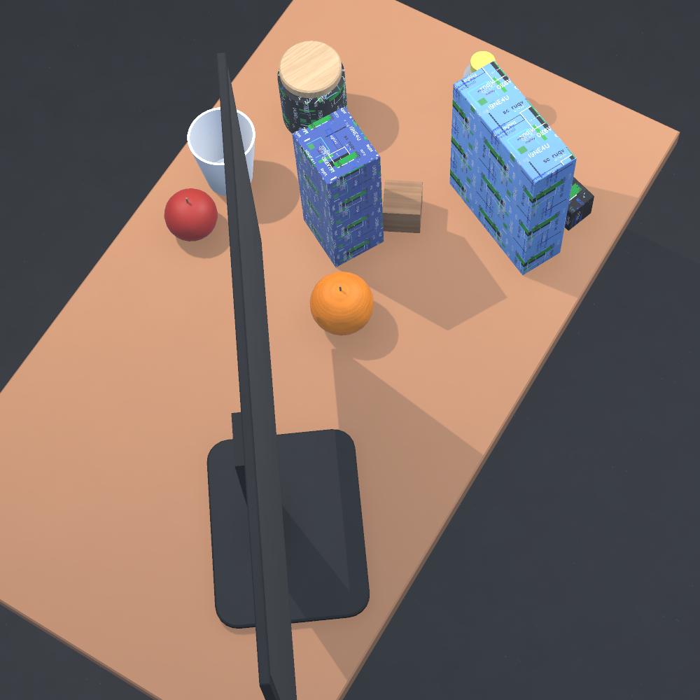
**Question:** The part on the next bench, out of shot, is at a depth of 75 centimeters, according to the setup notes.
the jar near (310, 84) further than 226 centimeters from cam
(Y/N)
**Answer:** N

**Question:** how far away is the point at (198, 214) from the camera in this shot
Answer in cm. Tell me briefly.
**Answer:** I'd estimate 185 centimeters.

